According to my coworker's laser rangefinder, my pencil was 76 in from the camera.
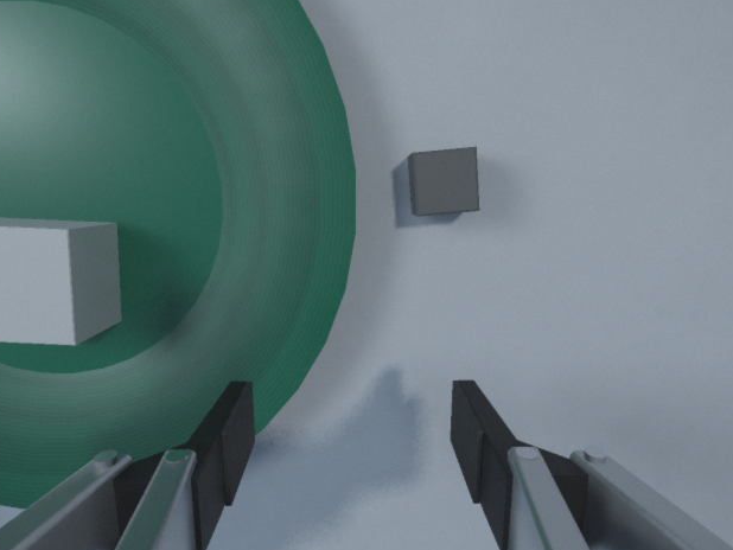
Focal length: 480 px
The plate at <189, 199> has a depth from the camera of 8 in.
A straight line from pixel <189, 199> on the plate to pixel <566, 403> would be 7 in long.
